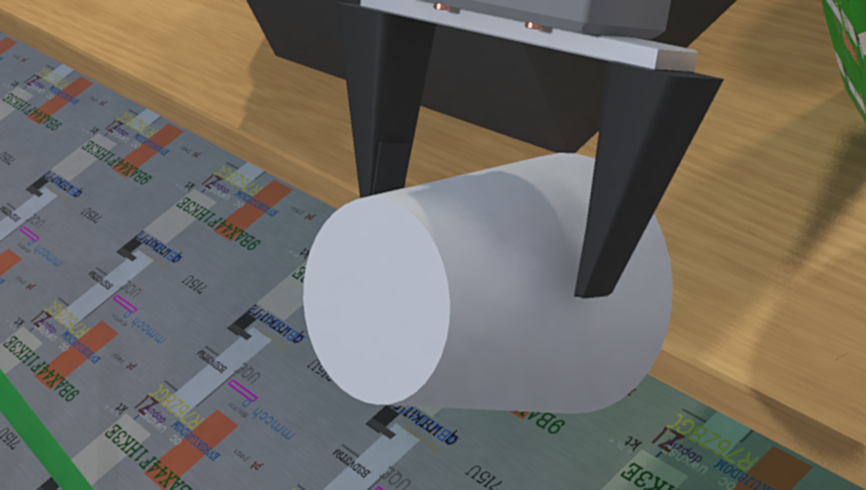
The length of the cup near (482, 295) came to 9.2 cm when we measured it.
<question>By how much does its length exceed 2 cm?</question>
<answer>7.2 cm</answer>
